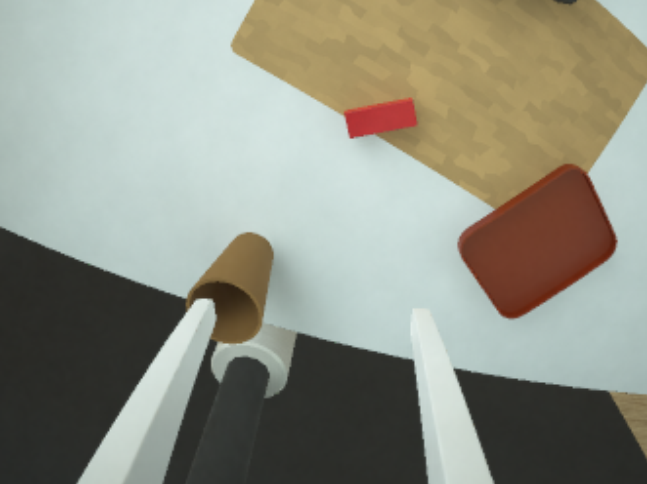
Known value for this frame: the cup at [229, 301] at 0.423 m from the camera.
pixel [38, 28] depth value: 0.376 m
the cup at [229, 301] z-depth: 0.423 m
